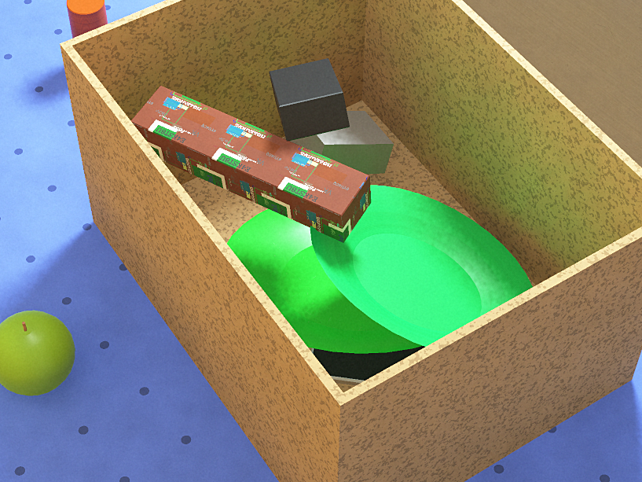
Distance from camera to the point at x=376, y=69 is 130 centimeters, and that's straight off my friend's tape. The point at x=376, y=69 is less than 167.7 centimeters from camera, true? Yes.
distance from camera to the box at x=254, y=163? About 107.6 centimeters.
